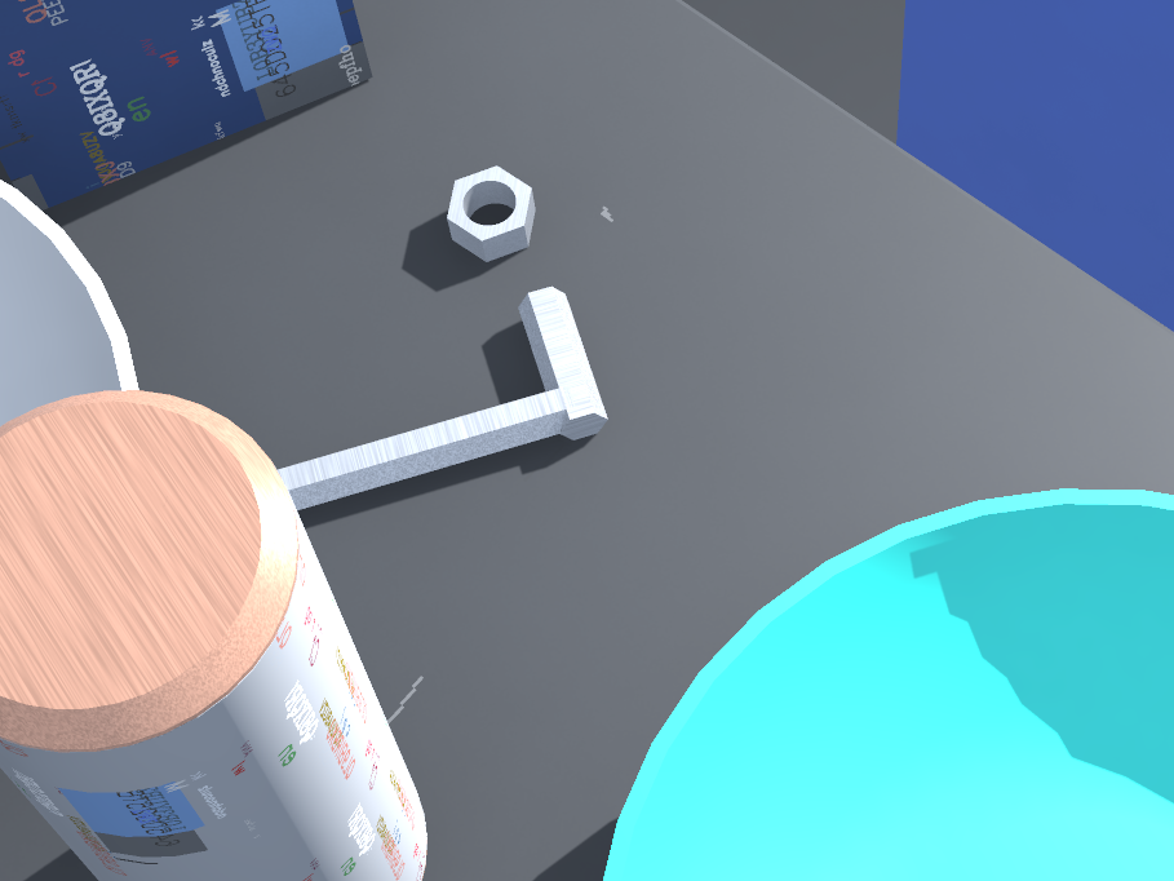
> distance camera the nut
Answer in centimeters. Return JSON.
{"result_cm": 49.7}
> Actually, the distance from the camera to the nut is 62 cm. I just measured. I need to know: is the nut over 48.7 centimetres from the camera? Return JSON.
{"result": true}
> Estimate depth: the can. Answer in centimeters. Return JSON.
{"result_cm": 38.5}
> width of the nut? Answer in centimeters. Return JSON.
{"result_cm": 2.2}
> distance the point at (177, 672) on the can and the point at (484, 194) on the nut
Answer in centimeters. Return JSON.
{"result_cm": 25.8}
